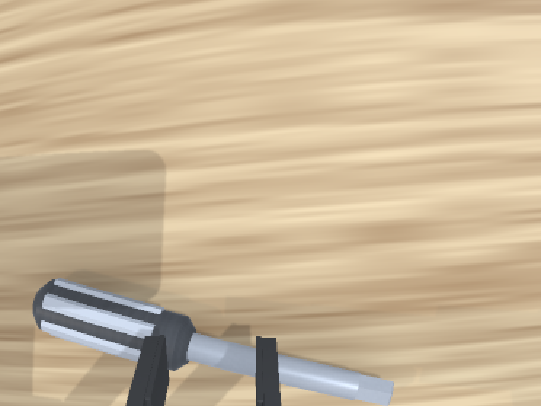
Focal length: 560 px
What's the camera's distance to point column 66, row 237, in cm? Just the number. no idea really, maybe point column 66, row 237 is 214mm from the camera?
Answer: 16.6
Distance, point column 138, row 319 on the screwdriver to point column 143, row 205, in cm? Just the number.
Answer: 3.2
